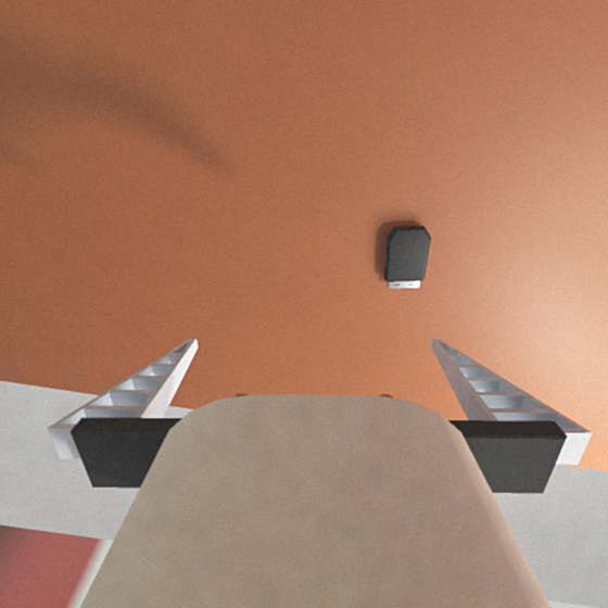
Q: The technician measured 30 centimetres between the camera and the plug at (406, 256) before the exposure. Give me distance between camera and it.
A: Using the given value, 30 centimetres.
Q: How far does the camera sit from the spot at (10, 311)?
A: The depth is 40 centimetres.
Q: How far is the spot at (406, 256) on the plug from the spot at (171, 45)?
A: 23 centimetres
